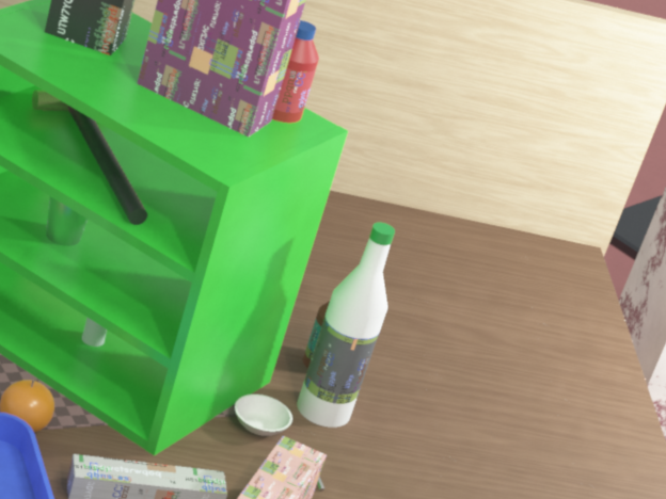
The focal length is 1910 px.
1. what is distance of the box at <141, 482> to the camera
About 235 cm.
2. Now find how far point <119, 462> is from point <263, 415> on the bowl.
About 29 cm.
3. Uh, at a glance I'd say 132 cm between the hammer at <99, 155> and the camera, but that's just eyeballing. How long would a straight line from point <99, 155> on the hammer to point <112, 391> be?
About 32 cm.
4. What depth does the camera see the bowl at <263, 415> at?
About 259 cm.
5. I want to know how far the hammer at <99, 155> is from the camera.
About 248 cm.
